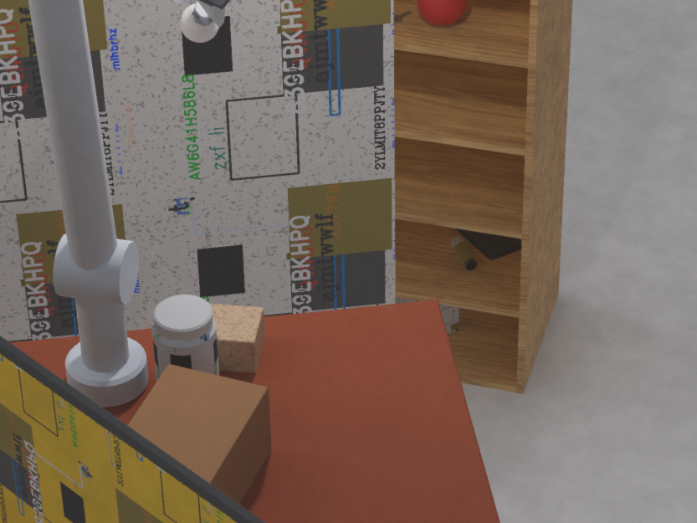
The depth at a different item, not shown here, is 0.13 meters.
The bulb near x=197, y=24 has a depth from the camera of 2.5 meters.
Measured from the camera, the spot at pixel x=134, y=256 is 2.3 meters away.
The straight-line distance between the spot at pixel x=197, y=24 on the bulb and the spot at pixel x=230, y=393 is 0.5 meters.
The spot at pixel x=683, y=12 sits 4.7 meters from the camera.
